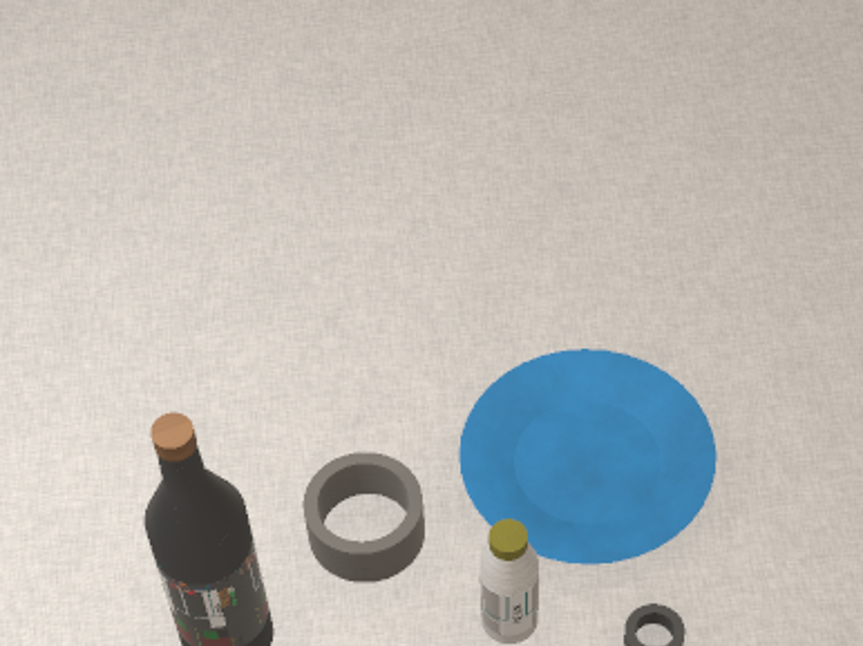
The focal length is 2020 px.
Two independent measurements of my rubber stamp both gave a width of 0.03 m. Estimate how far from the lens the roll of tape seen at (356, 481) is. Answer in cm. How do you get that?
Actual span ≈ 9.8 cm
Edge pixels: (305, 517), (423, 517)
Span in pixels = 423 - 305 = 118 px
Distance = focal length * actual span / span in pixels = 2020 * 9.8 / 118 = 167.8 cm
